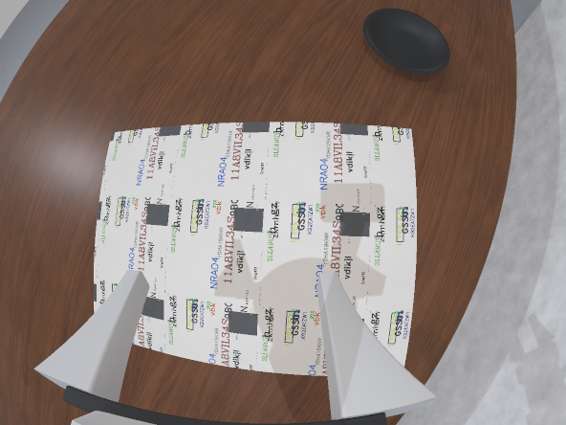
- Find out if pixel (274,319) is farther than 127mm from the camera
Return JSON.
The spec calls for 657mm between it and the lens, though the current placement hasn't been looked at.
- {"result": true}
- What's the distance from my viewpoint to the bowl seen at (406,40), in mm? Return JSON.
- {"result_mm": 215}
